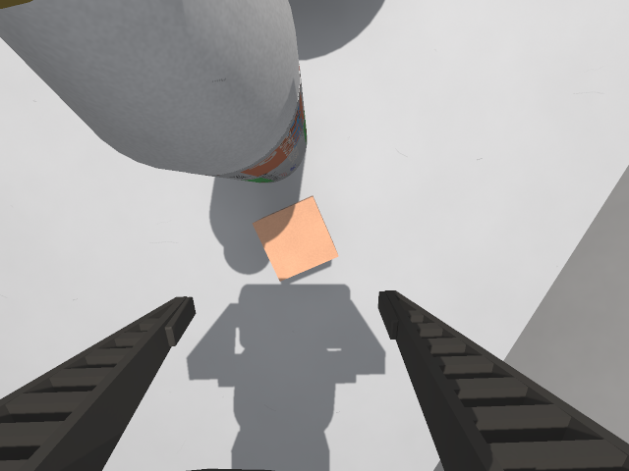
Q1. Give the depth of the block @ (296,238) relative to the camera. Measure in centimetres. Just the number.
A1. 16

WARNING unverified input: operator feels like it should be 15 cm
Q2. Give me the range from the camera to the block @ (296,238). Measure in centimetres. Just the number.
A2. 16

